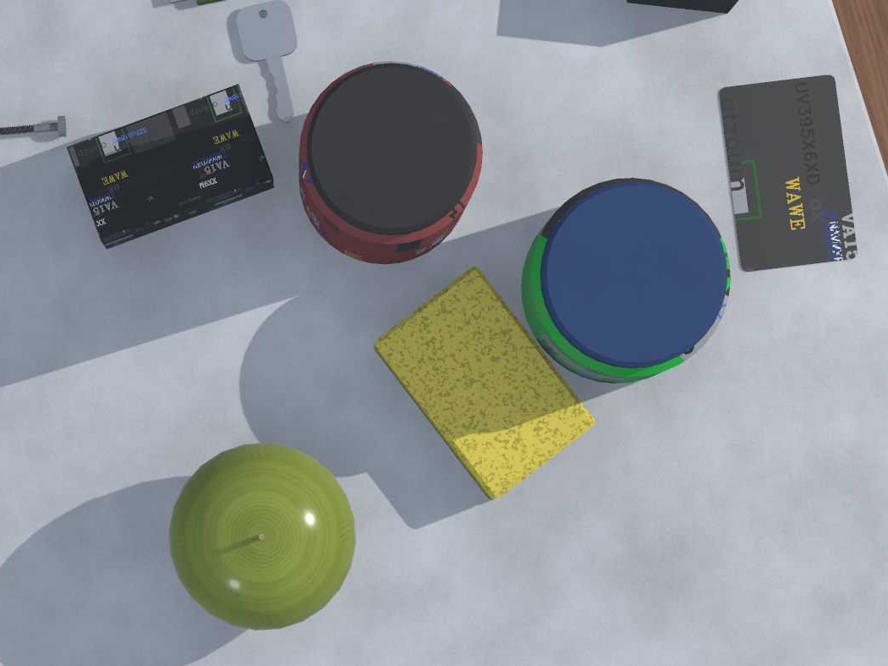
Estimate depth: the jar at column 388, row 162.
155 centimeters or so.
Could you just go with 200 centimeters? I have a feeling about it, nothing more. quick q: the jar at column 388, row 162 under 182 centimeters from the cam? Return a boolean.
True
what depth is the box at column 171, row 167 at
Its depth is about 164 centimeters.
